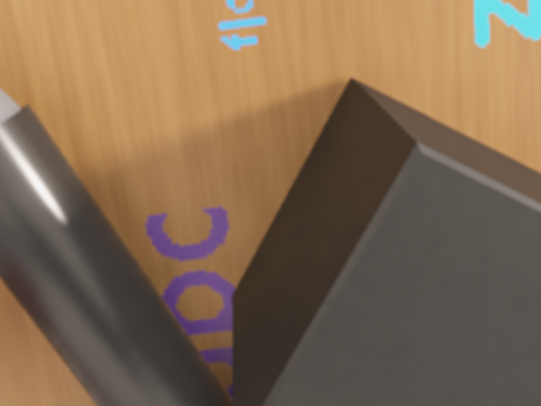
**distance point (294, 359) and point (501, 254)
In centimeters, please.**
2.4 cm

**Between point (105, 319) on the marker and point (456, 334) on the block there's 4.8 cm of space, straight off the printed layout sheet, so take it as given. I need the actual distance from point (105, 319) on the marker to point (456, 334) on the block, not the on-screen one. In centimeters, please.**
4.8 cm

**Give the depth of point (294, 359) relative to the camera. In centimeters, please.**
7.5 cm

